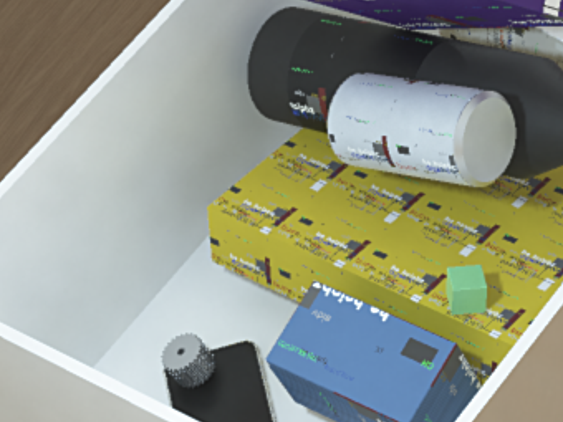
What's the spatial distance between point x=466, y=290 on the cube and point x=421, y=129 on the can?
Somewhere around 12 centimeters.
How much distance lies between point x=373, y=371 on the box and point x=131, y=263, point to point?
Somewhere around 26 centimeters.
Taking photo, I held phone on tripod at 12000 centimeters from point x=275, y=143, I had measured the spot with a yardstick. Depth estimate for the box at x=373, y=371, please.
It's roughly 180 centimeters from the lens.
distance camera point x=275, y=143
I think there's been a mix-up: it looks like 208 centimeters, not 12000 centimeters.
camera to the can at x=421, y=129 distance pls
About 180 centimeters from the camera.
